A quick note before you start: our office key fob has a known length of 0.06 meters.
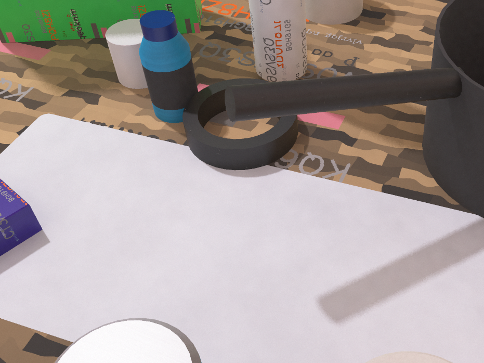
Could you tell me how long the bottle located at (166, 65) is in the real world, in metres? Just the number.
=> 0.1
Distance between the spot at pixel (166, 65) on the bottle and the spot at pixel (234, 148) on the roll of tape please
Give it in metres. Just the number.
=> 0.1
